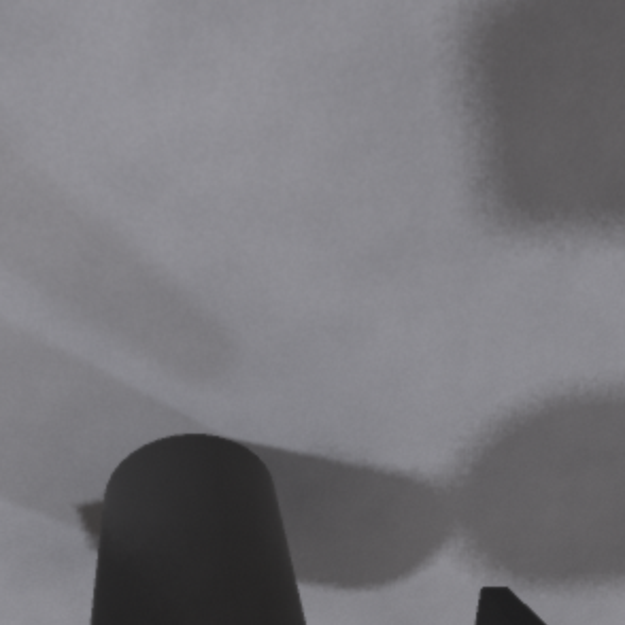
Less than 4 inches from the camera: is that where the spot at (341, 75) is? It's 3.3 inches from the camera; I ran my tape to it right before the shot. yes
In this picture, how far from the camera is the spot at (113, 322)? approximately 3.6 inches
